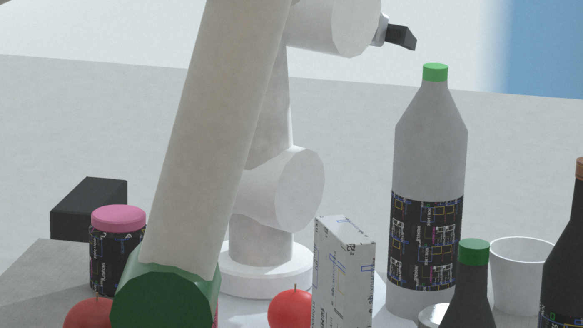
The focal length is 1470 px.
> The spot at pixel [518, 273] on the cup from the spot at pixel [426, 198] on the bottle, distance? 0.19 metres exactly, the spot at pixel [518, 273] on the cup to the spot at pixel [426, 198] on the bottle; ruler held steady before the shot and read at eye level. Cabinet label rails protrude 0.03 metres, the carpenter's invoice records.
0.19 metres
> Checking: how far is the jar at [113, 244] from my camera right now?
about 2.2 metres
